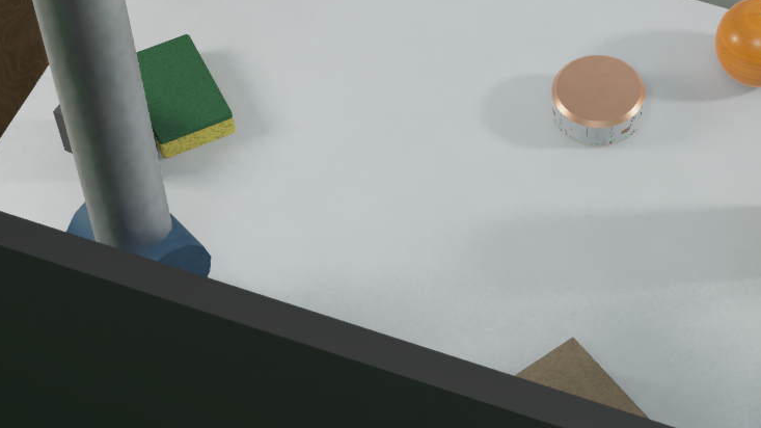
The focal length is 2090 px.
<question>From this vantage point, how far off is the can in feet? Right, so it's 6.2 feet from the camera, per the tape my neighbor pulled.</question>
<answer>The depth is 6.2 feet.</answer>
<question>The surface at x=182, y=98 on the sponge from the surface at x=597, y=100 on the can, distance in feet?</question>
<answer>1.2 feet</answer>
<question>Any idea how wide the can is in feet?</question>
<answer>0.3 feet wide.</answer>
